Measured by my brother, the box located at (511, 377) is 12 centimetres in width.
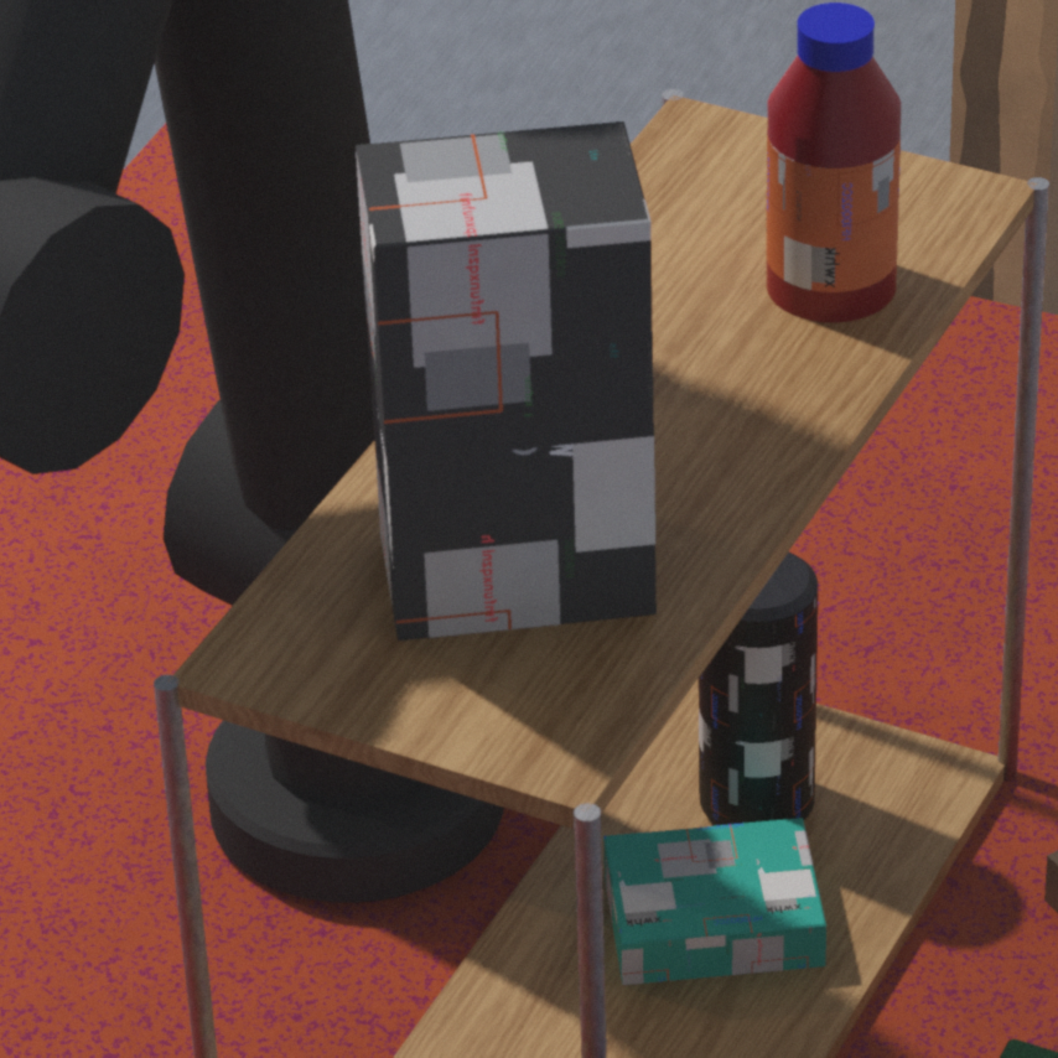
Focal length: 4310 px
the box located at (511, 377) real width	12 centimetres.
